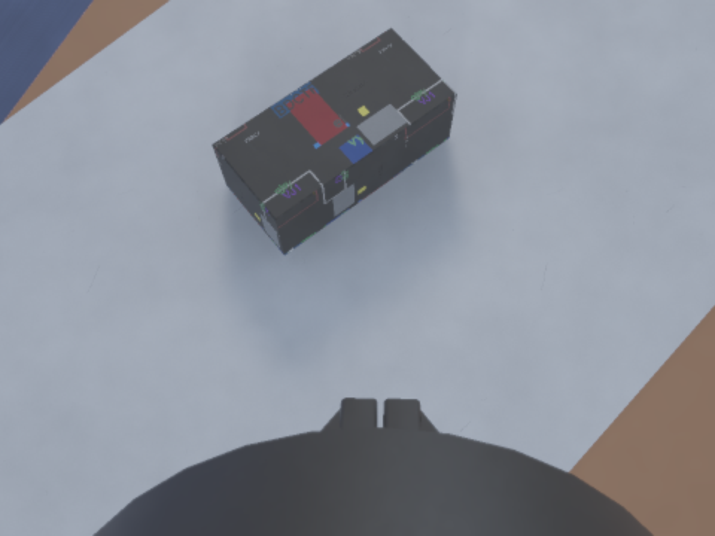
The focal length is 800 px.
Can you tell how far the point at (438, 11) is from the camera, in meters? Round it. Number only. 0.49
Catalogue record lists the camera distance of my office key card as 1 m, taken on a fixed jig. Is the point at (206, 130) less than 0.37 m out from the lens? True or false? False
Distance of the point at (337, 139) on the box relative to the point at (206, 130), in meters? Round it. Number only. 0.1
